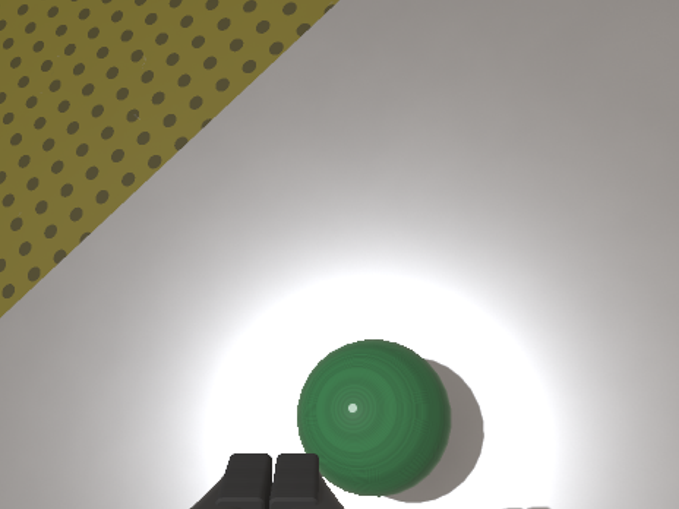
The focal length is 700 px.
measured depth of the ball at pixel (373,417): 23 cm
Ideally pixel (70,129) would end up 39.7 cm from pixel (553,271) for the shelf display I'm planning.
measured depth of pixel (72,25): 41 cm
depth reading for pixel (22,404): 33.8 cm
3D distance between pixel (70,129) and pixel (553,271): 26.7 cm
